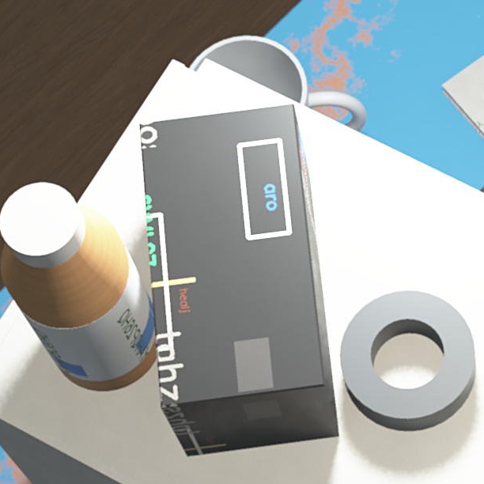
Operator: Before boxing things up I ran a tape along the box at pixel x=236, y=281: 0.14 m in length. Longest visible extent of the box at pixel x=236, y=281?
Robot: 0.14 m.
